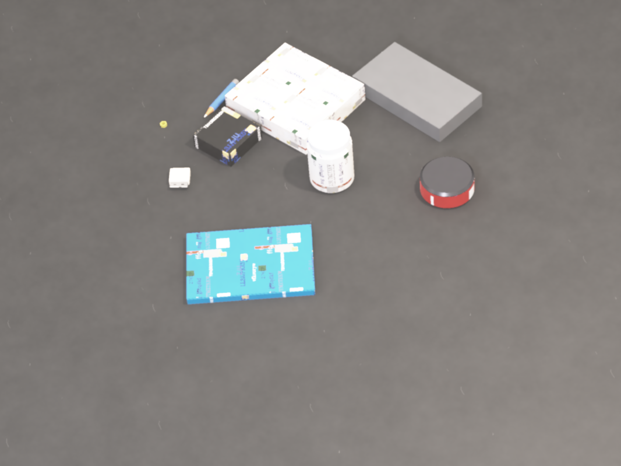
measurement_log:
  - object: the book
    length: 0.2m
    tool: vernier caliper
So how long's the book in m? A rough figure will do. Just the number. 0.2
